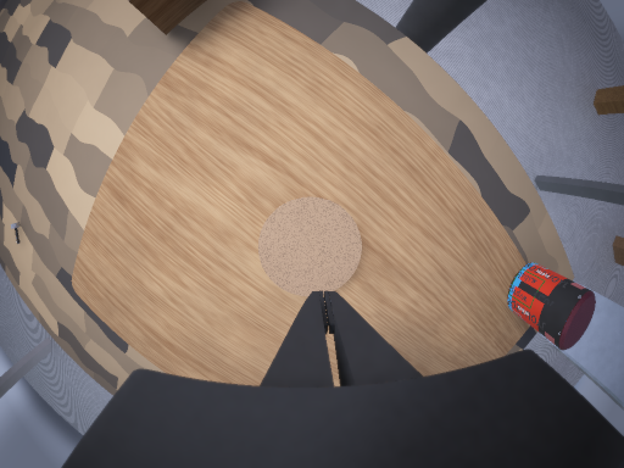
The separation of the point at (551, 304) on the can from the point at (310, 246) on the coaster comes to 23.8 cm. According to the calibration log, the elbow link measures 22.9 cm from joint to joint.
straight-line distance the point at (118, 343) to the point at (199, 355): 12.1 cm
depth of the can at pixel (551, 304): 15.6 cm
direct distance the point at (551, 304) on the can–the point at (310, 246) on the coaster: 23.8 cm
